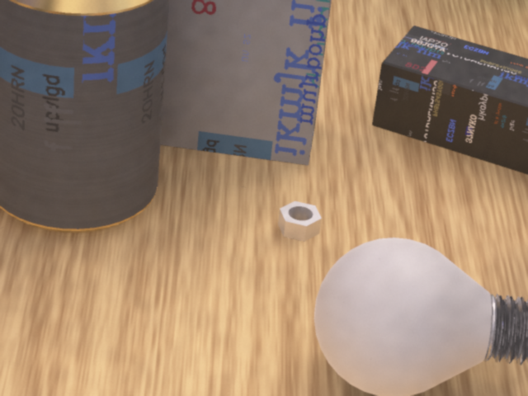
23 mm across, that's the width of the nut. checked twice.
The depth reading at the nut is 826 mm.
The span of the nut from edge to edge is 23 mm.
